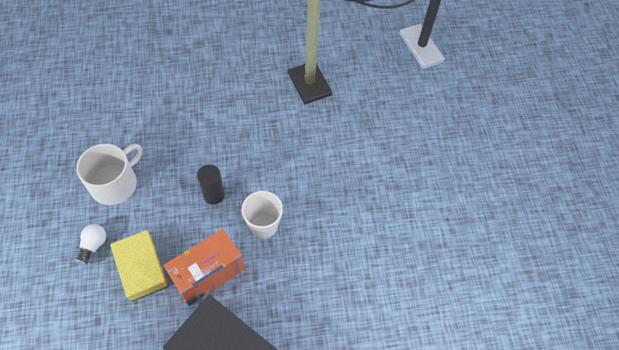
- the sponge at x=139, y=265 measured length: 11.1 cm.
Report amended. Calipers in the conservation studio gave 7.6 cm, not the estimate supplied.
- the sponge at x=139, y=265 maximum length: 7.6 cm.
